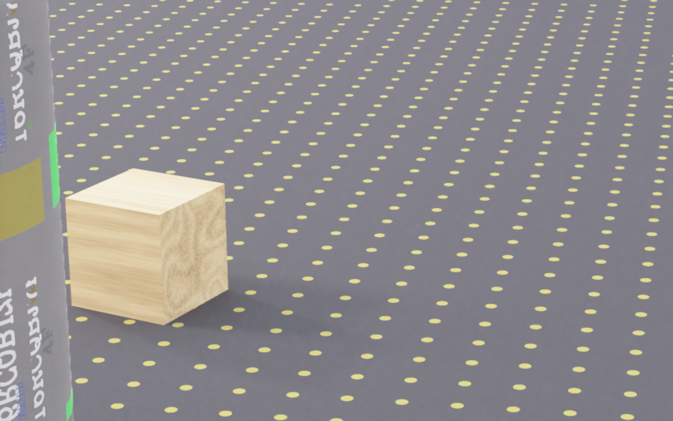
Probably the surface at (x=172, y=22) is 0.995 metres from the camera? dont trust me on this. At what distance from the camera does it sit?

Approximately 1.147 metres.

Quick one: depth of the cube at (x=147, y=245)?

Its depth is about 0.675 metres.

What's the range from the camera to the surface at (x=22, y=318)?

Maybe 0.479 metres.

